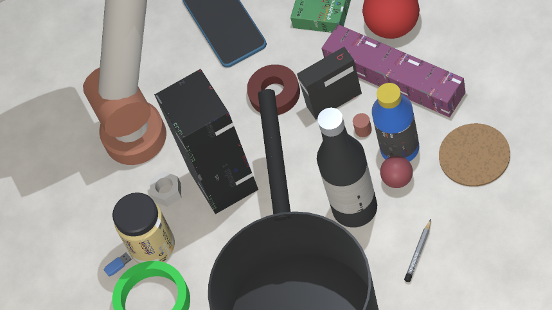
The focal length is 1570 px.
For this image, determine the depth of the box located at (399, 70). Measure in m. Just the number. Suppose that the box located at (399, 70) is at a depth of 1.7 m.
1.7
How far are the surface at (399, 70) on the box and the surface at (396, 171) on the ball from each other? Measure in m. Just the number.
0.12
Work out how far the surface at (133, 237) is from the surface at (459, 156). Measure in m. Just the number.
0.36
